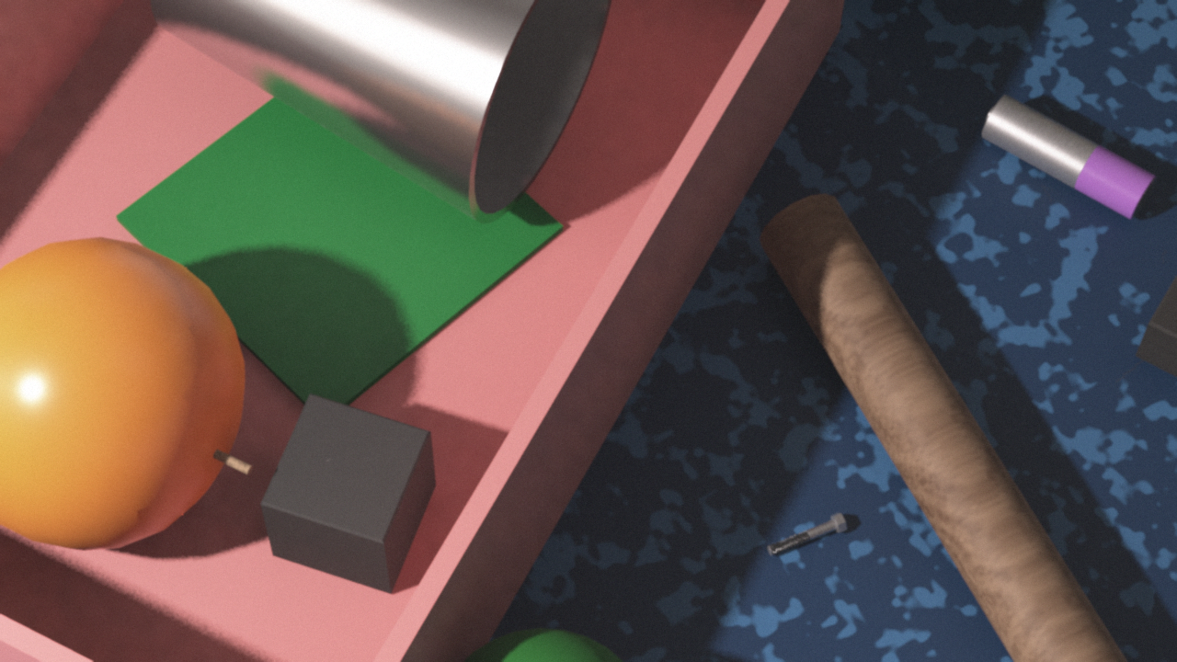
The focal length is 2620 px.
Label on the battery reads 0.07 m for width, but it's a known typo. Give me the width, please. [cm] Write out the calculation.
Distance from the camera ≈ 75.4 cm
Edges: (1056, 177), (1079, 134)
Span in the image = √((1079 - 1056)² + (177 - 134)²) = 49 px
Real span = distance from the camera · span in the image / focal length = 75.4 · 49 / 2620 = 1.4 cm
